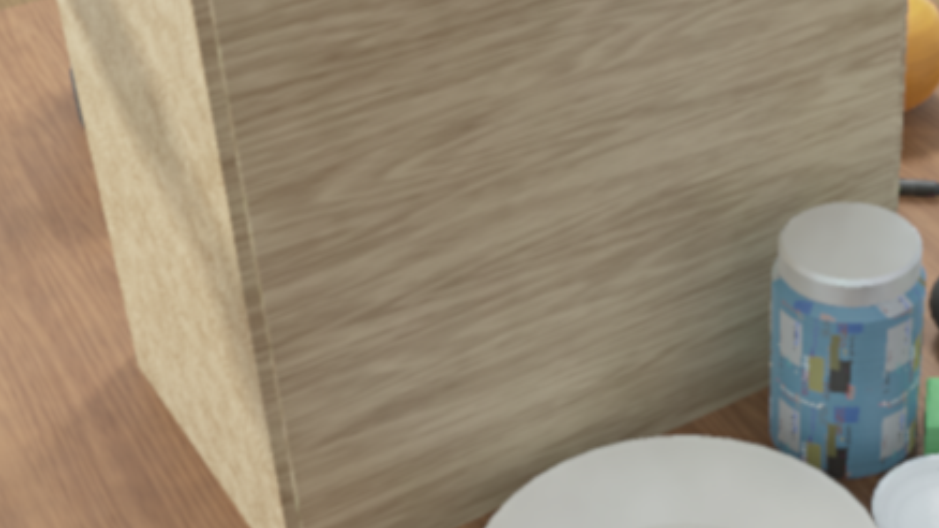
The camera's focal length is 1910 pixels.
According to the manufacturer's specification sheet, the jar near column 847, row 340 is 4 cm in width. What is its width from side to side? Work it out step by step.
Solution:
Physical size ~ 4.0 cm (your figure)
There's nothing to calculate: the width is 4.0 cm.
